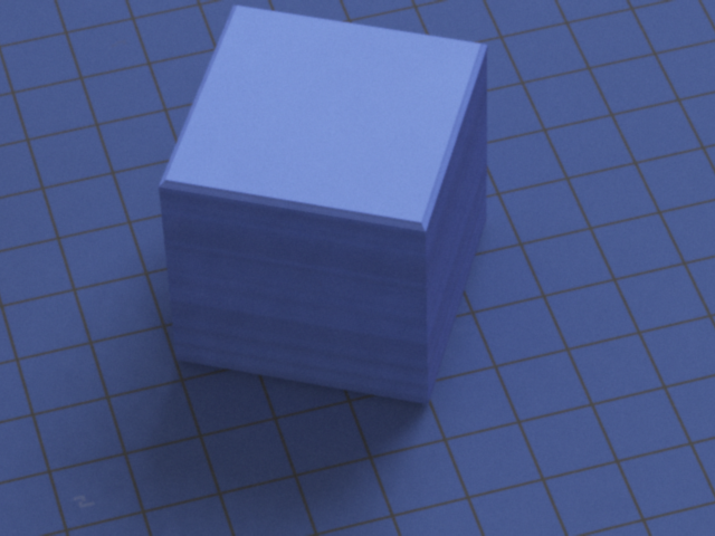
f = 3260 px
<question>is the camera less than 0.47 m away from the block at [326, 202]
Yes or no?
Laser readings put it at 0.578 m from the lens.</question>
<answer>no</answer>
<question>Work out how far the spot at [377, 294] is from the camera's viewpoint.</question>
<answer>That's 0.589 m.</answer>
